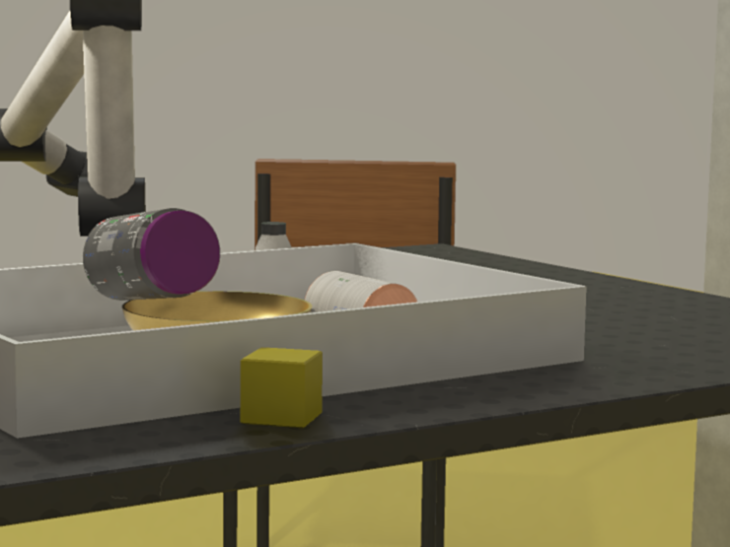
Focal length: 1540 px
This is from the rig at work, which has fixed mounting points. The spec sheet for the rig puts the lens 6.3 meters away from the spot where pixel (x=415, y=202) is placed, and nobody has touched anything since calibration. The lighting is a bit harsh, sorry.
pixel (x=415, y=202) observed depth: 6.3 meters
